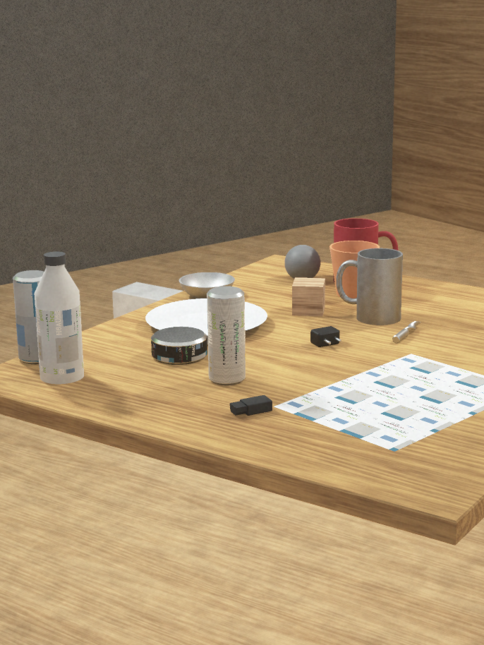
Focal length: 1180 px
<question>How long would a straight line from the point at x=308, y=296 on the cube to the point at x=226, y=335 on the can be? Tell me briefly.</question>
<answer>Approximately 0.35m.</answer>
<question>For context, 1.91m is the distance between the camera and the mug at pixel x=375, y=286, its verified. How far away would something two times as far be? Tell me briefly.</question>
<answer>That would be 3.82m.</answer>
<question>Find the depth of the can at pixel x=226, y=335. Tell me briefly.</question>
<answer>Depth: 1.65m.</answer>
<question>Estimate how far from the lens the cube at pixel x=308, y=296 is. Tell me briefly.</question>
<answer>1.97m from the camera.</answer>
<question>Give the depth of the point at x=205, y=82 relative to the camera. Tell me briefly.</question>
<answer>That's 5.65m.</answer>
